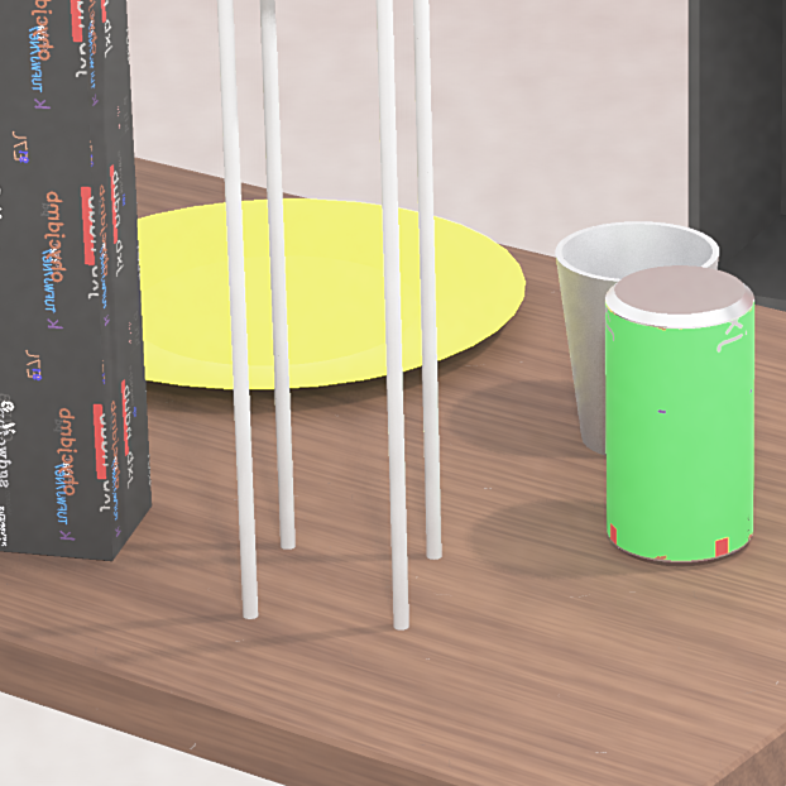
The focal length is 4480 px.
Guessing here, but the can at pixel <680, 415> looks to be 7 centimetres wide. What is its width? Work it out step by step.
Depth ≈ 199.3 cm
Endpoints: (607, 415), (753, 415)
Apparent size = 753 - 607 = 146 px
Real size = depth * apparent size / focal length = 199.3 * 146 / 4480 = 6.5 cm
